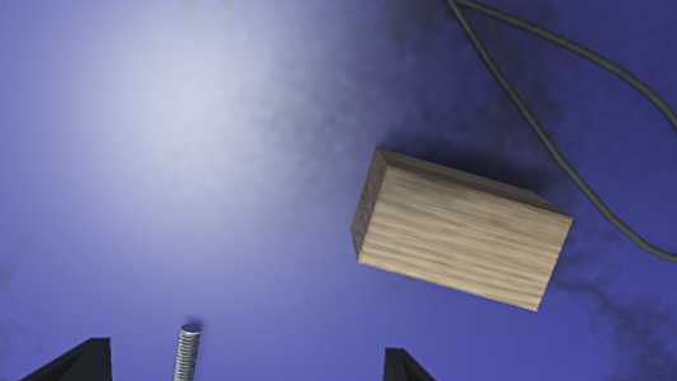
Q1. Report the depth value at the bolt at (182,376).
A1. ~23.6 cm

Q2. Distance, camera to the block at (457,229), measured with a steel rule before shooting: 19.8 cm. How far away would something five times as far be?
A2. 99 cm

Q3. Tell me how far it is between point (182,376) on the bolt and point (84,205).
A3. ~7.3 cm

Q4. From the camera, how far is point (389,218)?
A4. ~19.6 cm

